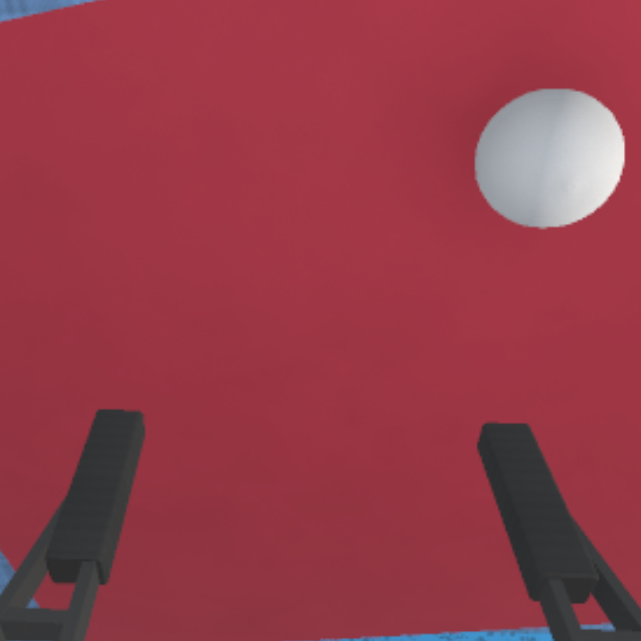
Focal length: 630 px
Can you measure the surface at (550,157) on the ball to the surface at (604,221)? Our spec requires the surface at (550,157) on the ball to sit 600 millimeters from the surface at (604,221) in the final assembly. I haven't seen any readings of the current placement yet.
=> 71 millimeters
